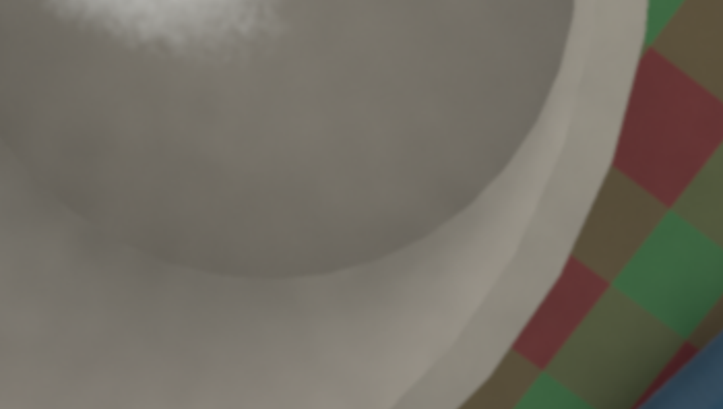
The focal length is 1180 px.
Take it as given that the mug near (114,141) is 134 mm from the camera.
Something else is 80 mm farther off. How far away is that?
214 mm.
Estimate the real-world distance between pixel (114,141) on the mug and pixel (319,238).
24 mm.
